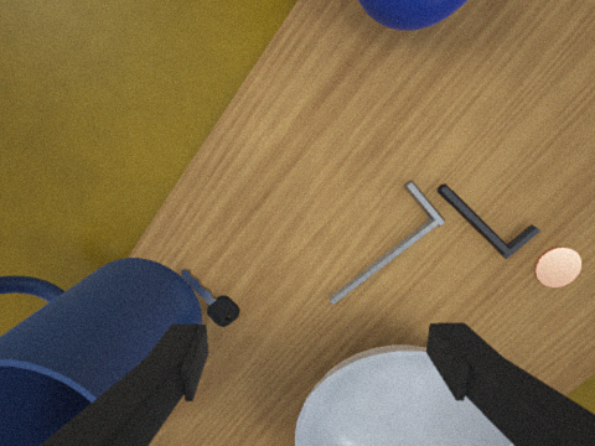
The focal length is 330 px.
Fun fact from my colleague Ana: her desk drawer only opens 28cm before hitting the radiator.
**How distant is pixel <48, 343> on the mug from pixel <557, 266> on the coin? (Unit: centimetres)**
Around 27cm, point to point.

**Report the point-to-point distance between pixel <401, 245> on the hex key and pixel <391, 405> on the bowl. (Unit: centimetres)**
~12cm

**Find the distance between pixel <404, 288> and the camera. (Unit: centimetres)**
I'd estimate 22cm.

